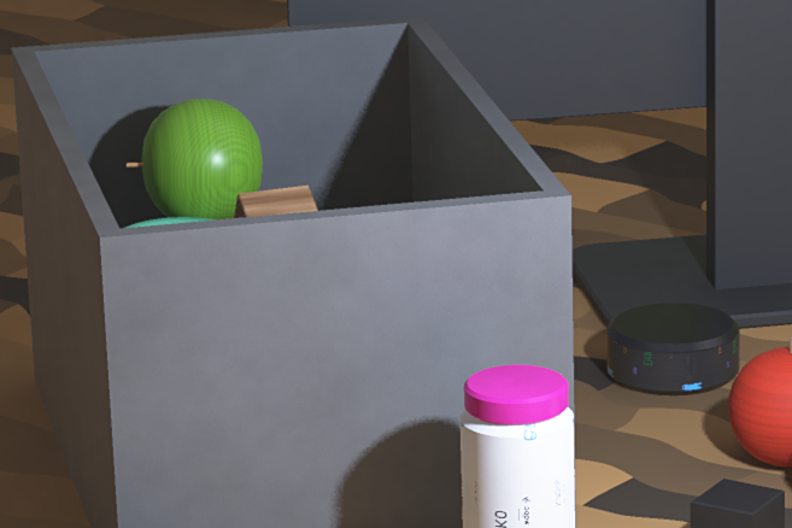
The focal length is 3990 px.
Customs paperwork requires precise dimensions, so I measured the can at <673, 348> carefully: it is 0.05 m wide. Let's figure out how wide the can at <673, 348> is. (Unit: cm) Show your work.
Actual size ≈ 5.0 cm (as stated)
There's nothing to calculate: the width is 5.0 cm.
